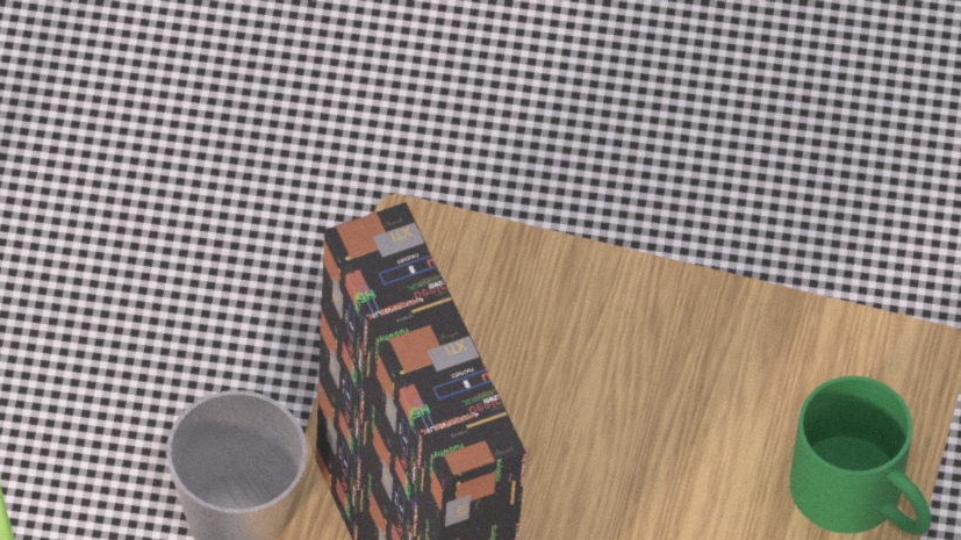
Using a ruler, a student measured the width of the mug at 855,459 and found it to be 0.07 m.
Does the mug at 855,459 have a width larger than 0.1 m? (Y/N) N.
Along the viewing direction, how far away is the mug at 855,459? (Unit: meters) About 4.62 m.
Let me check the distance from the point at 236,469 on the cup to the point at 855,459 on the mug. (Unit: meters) About 0.39 m.
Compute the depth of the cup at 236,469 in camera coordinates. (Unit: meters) About 4.61 m.
